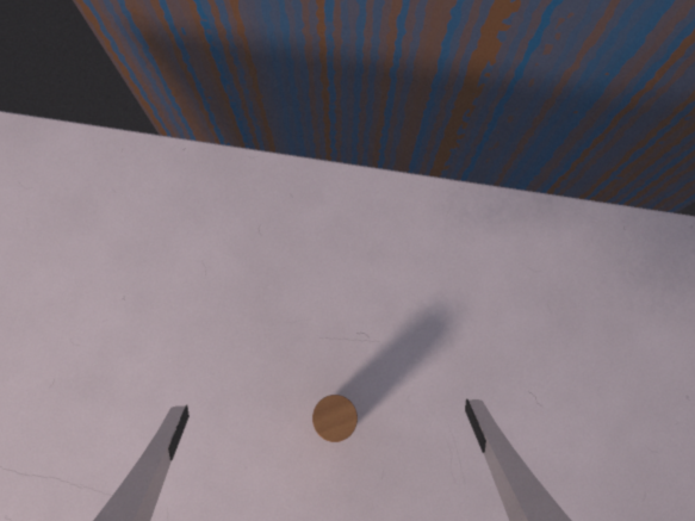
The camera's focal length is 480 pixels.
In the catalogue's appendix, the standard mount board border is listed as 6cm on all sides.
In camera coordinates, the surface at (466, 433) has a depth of 28cm.
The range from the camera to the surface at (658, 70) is 56cm.
